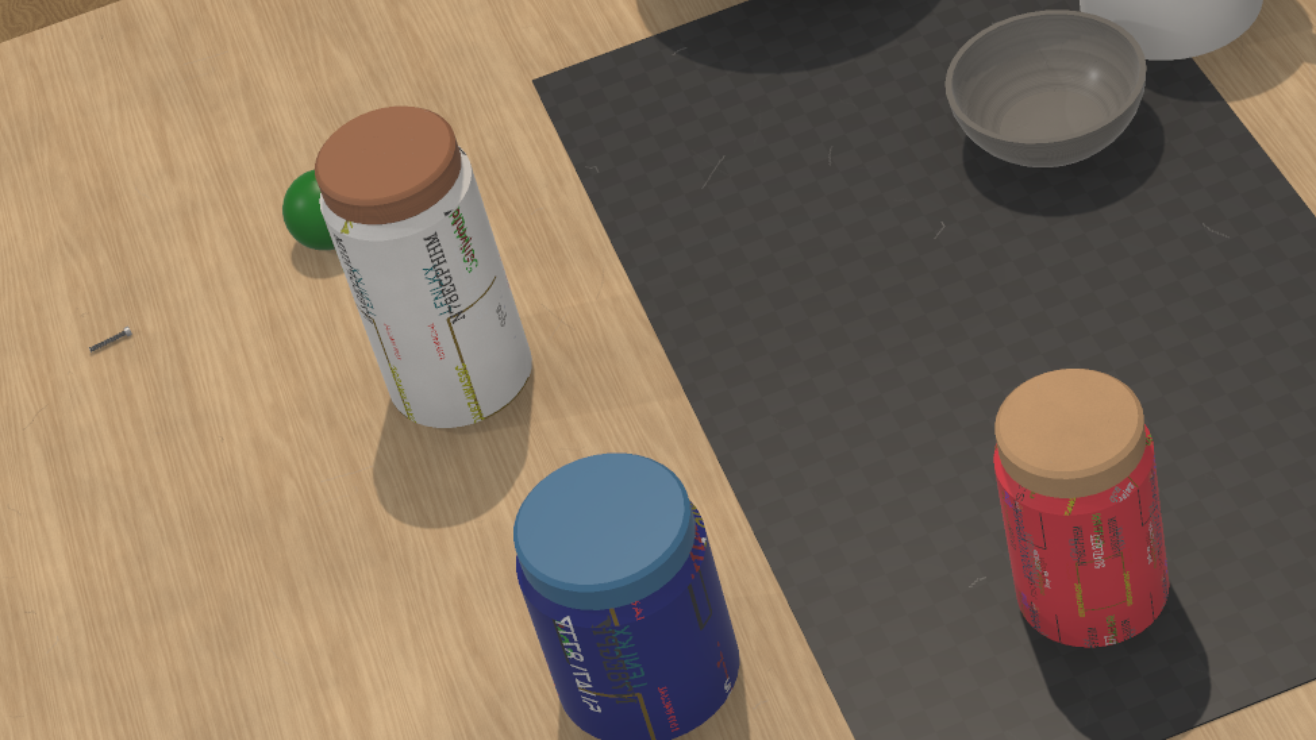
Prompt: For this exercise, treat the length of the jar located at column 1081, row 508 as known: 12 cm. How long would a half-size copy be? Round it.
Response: Going by the figure you gave, it's 6 cm.

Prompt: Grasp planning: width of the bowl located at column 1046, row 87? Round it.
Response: 10 cm wide.

